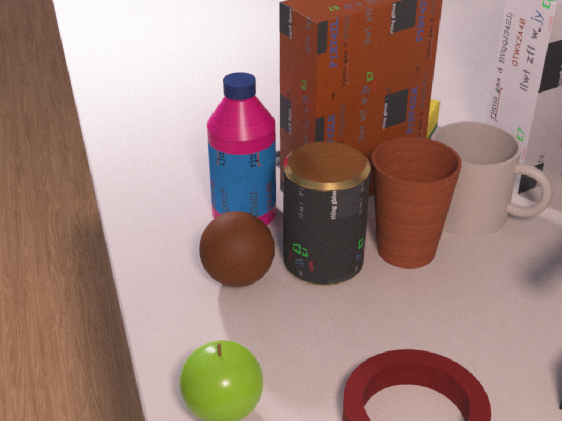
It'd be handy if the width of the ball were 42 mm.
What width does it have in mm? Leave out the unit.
64
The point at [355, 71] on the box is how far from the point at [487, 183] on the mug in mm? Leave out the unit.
158
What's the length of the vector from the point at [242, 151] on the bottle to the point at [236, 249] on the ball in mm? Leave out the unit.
102
